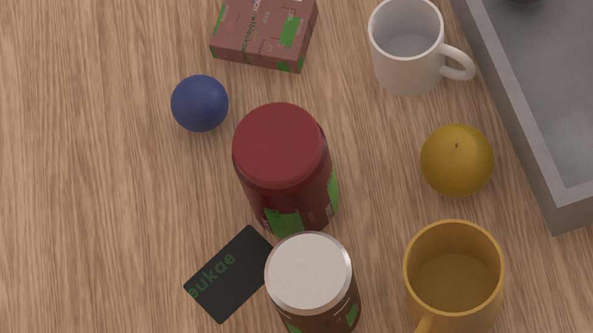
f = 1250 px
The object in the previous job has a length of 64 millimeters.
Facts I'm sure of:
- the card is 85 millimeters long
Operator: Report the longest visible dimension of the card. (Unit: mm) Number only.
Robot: 85
